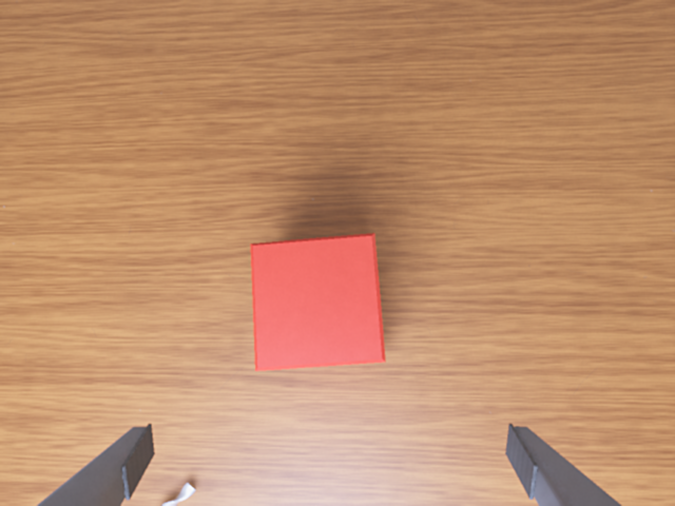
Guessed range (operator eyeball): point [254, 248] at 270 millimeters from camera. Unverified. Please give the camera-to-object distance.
204 millimeters
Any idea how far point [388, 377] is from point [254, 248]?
102 millimeters
